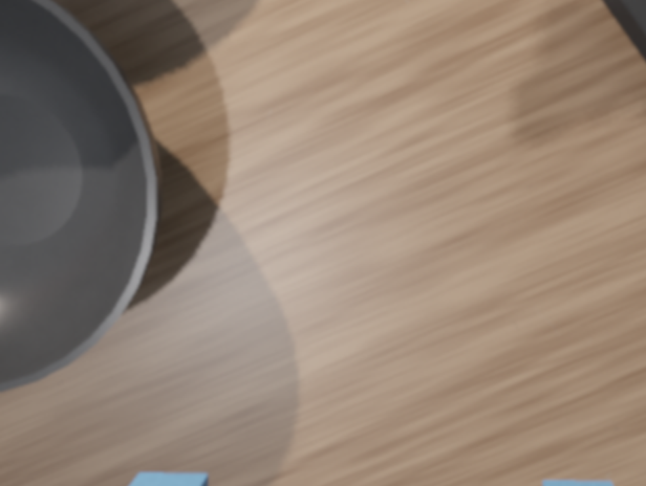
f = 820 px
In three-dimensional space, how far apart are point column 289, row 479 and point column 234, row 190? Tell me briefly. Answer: About 12.3 cm, straight-line.
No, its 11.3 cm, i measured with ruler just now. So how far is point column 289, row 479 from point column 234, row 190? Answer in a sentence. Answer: It's 11.3 cm, as stated.
